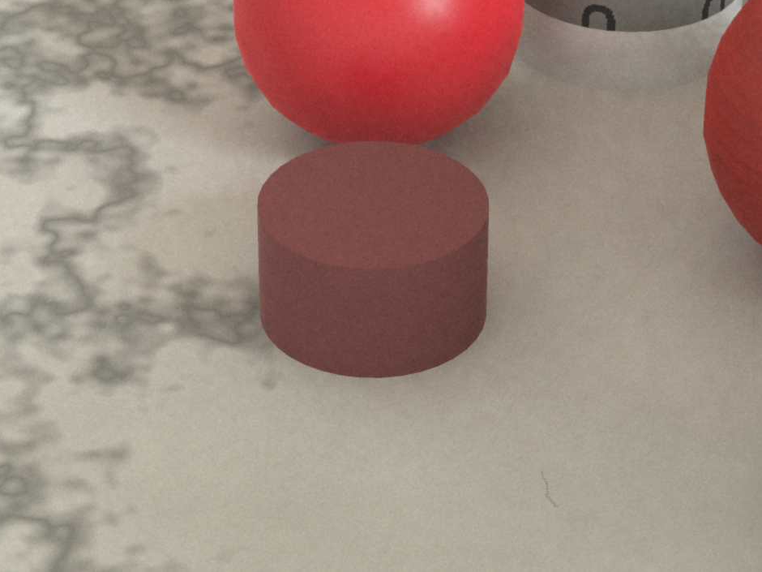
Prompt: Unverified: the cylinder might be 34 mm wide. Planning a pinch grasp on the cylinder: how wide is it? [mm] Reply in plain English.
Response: 43 mm

